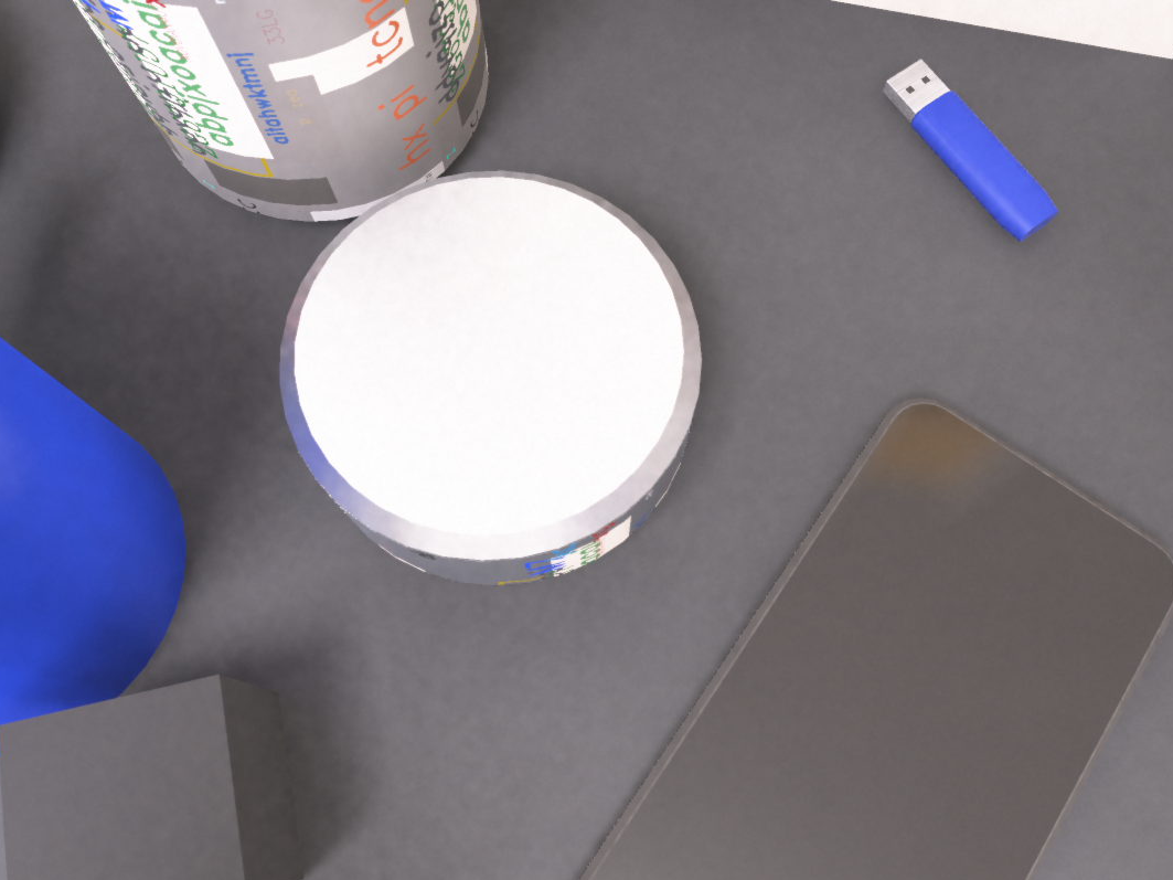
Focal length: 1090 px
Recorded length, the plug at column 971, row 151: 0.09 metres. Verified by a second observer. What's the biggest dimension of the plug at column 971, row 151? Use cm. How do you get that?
Actual size ≈ 9.0 cm (given)
So the length is 9.0 cm.
